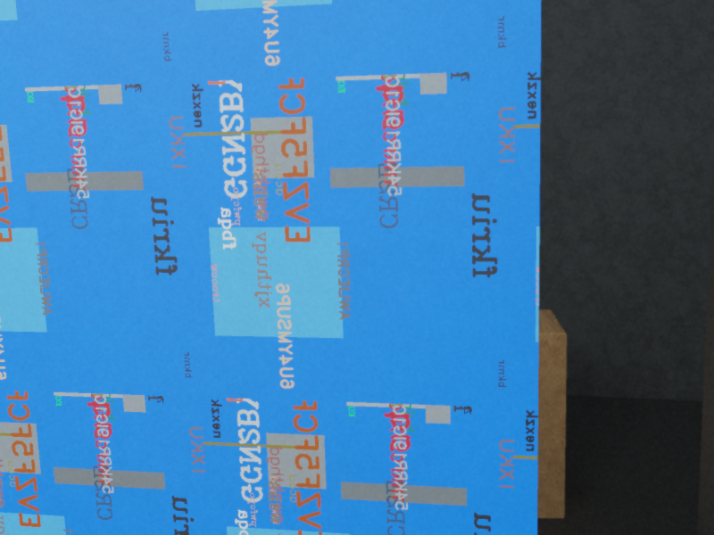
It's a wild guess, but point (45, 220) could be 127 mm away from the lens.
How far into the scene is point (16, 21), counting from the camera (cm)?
16.7 cm
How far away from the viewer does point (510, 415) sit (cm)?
16.3 cm
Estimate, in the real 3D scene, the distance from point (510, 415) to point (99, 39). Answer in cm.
10.2 cm
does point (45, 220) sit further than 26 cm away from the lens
no
